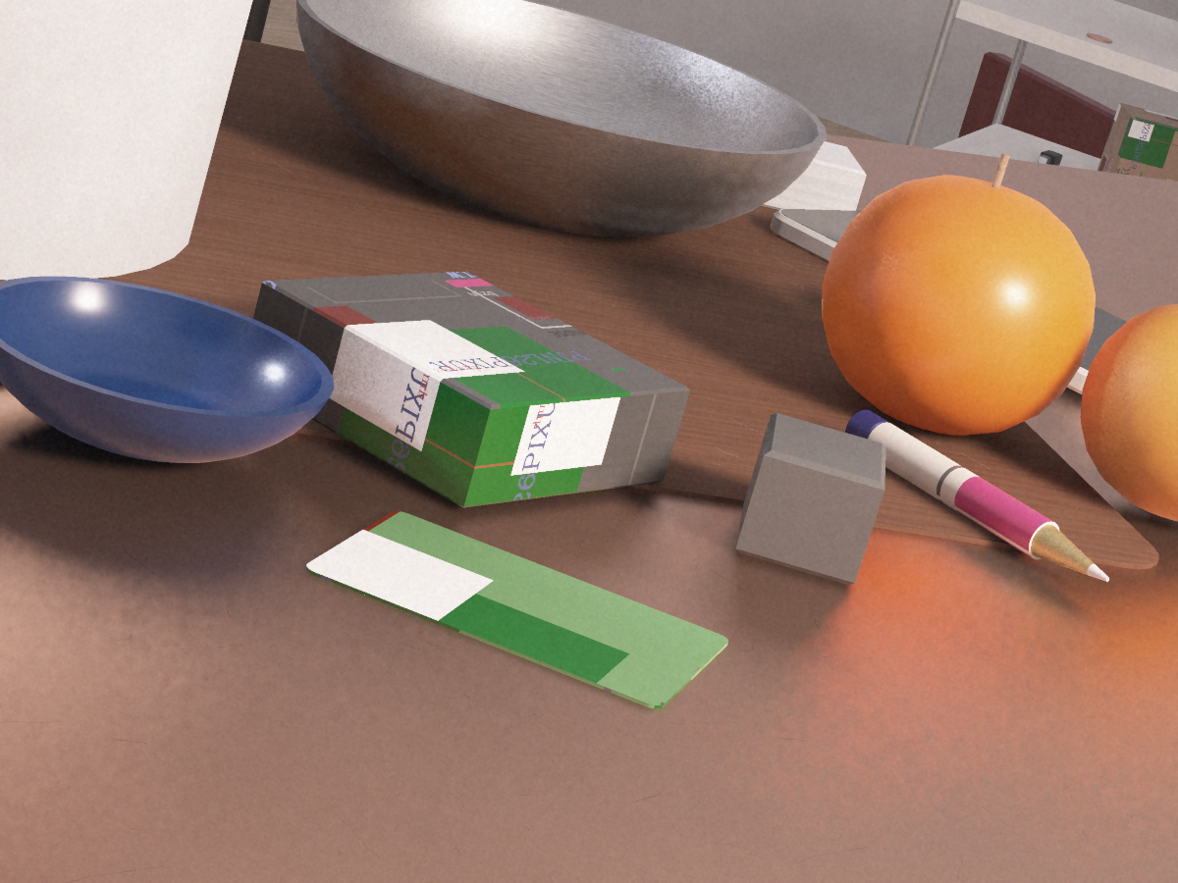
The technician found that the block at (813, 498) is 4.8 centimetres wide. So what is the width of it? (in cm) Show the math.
Actual size = 4.8 cm (from the question)
So the width is 4.8 cm.
